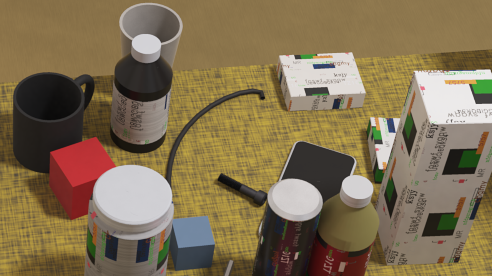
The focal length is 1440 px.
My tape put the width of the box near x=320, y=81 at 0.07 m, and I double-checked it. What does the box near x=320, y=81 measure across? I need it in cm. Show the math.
Actual size: about 7.0 cm (your figure)
Answer: 7.0 cm
